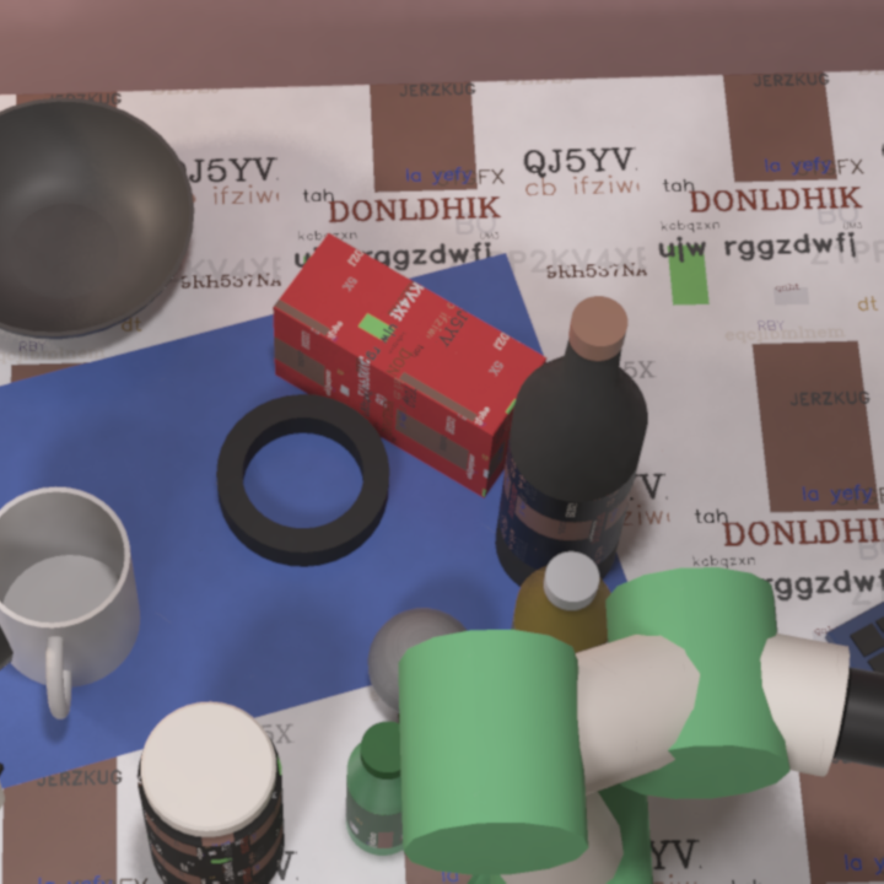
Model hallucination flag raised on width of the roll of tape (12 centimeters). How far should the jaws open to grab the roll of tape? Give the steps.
Depth ~ 172.4 cm
Edges: (216, 480), (388, 480)
Size in pixels = 388 - 216 = 172 px
Focal length ~ 2760 px
Real size = depth * size in pixels / focal length = 172.4 * 172 / 2760 = 10.7 cm
